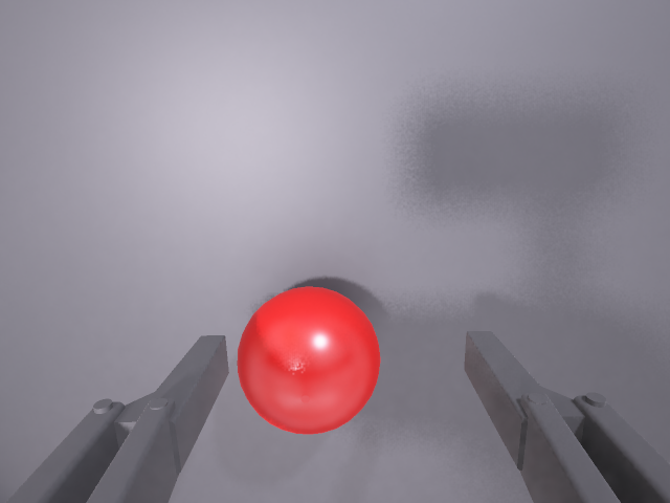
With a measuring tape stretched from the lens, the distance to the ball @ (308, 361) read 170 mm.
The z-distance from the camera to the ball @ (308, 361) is 170 mm.
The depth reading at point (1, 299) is 230 mm.
